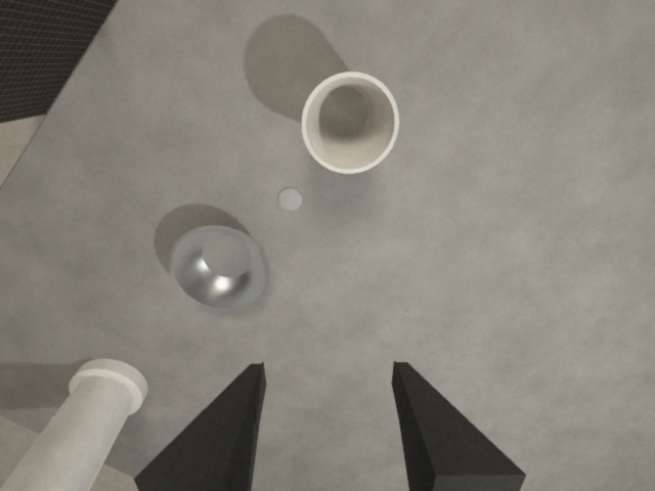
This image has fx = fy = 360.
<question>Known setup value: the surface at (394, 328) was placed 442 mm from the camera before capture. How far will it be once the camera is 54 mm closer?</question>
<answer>388 mm</answer>
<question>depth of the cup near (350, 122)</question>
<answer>~325 mm</answer>
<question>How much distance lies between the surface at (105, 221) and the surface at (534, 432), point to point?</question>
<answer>~641 mm</answer>
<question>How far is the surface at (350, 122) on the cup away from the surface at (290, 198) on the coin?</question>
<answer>~94 mm</answer>
